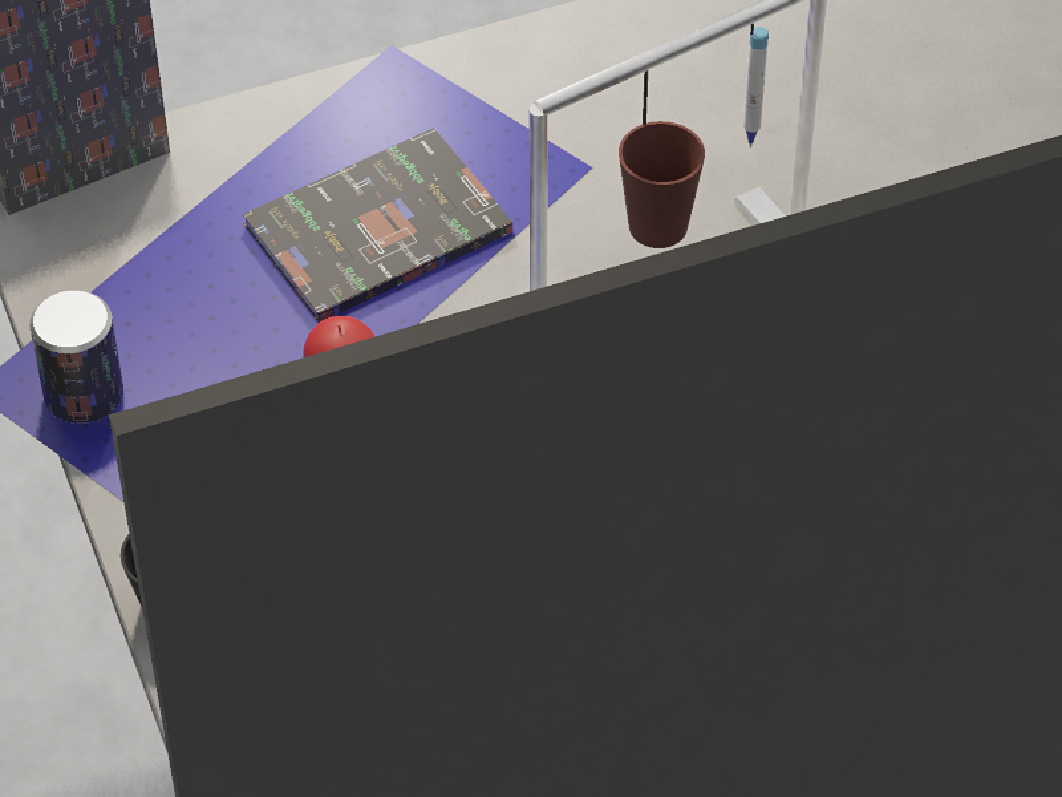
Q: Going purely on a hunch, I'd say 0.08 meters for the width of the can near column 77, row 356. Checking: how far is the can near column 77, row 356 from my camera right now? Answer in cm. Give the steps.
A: Actual span ≈ 7.1 cm
Endpoints: (37, 363), (115, 350)
Span in pixels = √((115 − 37)² + (363 − 350)²) = 79 px
Focal length ≈ 3070 px
Distance from the camera = focal length × actual span / span in pixels = 3070 × 7.1 / 79 = 275.9 cm
